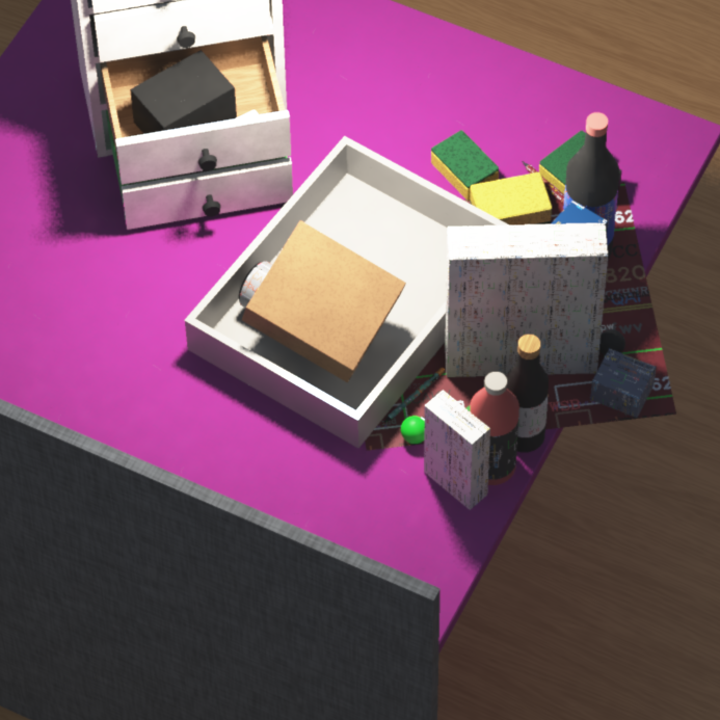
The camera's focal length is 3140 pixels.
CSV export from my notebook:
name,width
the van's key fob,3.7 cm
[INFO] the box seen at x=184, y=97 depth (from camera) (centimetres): 454
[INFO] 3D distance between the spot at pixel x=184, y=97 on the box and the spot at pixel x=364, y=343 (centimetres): 46
